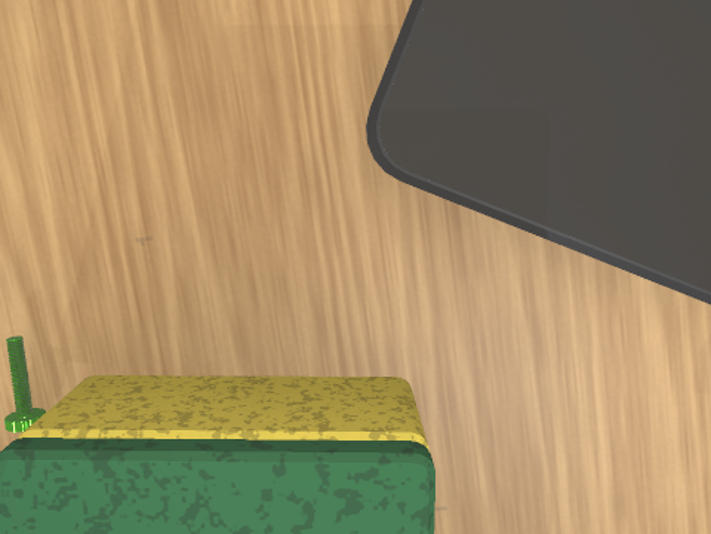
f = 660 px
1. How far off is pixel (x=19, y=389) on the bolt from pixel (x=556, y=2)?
115 mm
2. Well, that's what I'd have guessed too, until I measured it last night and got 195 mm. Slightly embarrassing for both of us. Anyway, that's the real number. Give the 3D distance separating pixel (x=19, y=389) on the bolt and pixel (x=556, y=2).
195 mm
